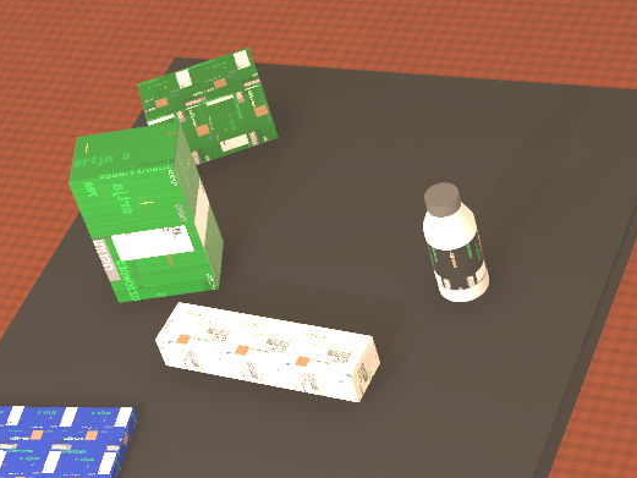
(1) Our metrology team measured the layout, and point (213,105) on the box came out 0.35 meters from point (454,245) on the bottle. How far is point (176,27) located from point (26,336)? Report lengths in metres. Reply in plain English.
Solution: The direct distance between point (176,27) and point (26,336) works out to 1.55 meters.
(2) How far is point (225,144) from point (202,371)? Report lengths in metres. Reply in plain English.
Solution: A straight line from point (225,144) to point (202,371) would be 0.3 meters long.
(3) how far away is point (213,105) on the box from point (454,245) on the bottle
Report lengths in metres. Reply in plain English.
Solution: A string stretched from point (454,245) on the bottle to point (213,105) on the box would measure 0.35 meters.
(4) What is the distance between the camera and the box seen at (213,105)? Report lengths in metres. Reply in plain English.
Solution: The box seen at (213,105) has a depth from the camera of 2.03 meters.
